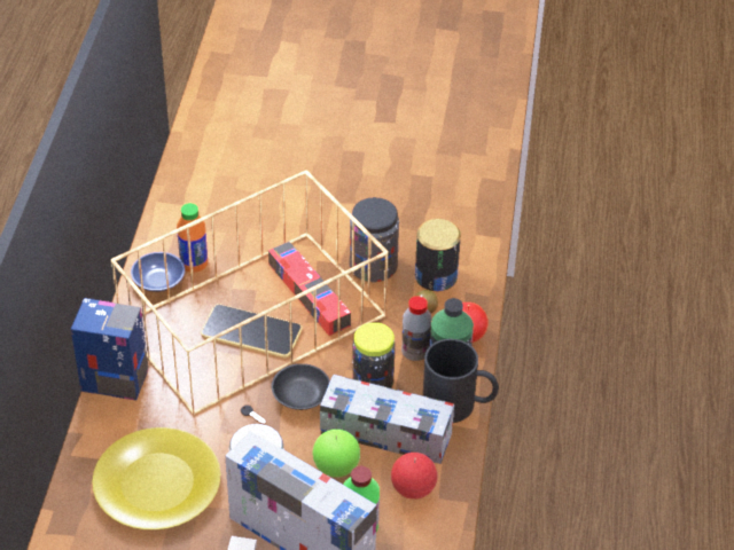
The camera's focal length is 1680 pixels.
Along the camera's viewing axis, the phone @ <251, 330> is 2.8 metres out.
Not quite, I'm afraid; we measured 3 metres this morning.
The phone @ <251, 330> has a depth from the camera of 3 metres.
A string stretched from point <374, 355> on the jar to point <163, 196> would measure 0.7 metres.
